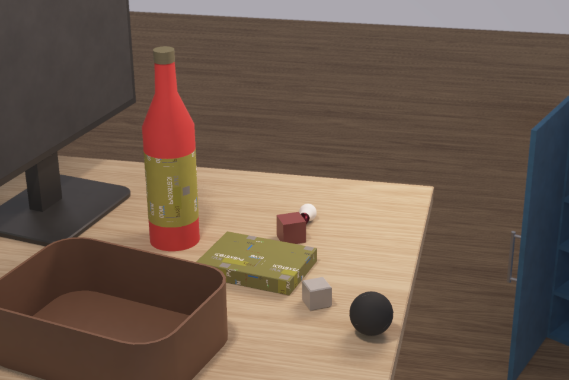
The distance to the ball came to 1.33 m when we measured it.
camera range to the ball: 1.33 m
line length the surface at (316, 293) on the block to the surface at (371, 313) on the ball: 0.11 m
